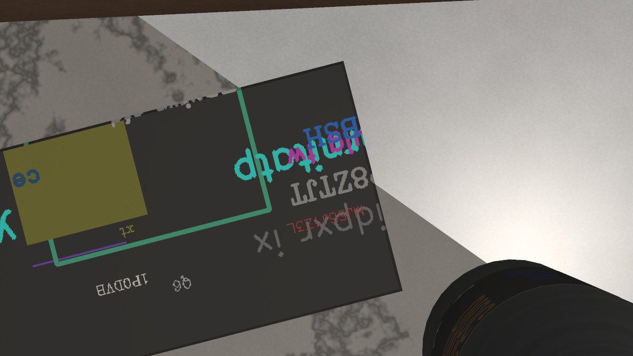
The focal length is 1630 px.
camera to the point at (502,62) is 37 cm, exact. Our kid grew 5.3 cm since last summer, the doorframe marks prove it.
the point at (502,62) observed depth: 37 cm
